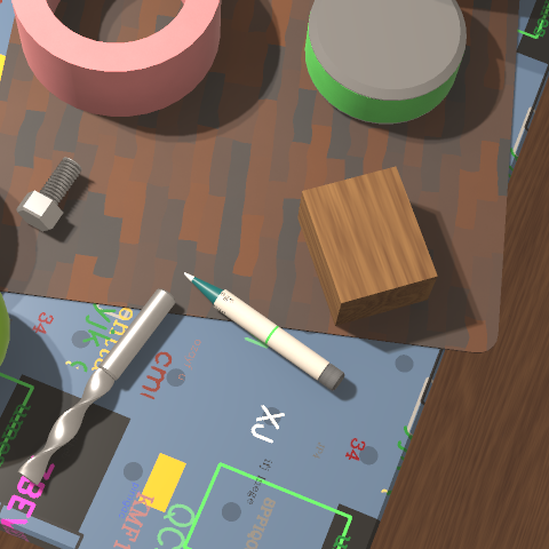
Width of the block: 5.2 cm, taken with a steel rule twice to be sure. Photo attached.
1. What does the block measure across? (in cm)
5.2 cm.
